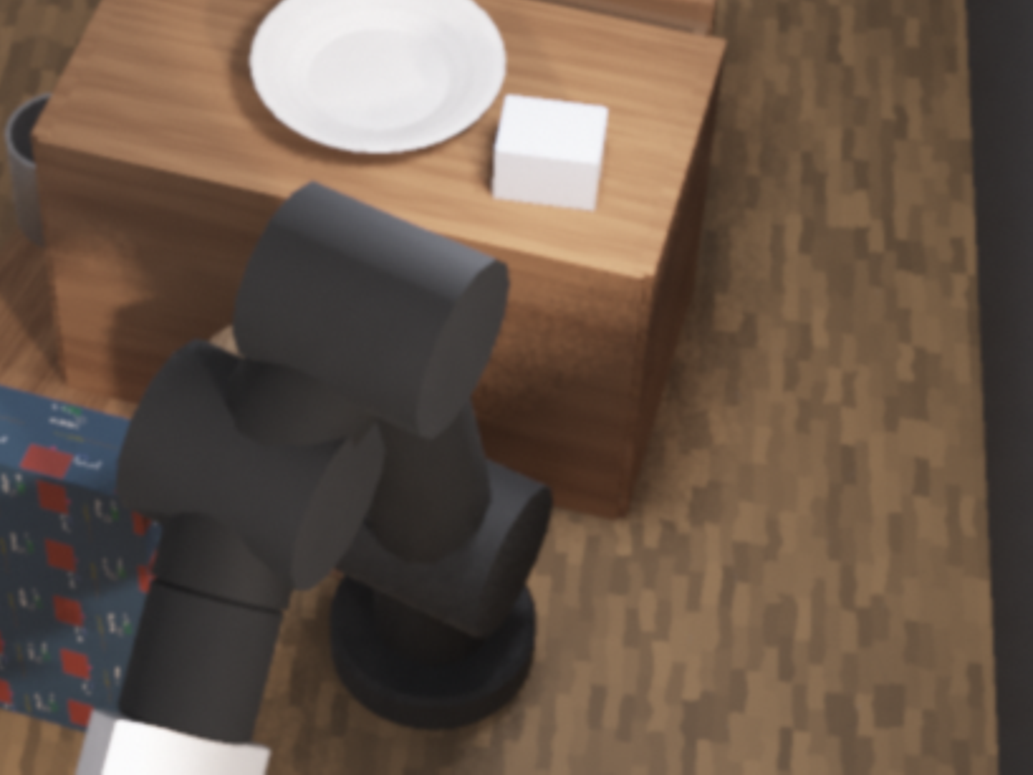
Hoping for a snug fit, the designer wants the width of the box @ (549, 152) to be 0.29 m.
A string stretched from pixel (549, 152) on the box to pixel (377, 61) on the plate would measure 0.16 m.
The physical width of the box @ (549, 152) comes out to 0.06 m.
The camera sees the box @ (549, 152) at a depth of 1.73 m.
